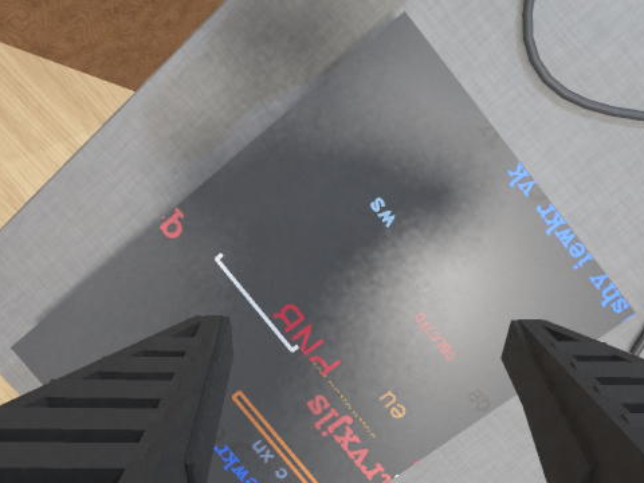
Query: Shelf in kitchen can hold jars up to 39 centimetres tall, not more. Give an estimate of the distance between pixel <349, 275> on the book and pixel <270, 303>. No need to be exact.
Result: ~4 centimetres.
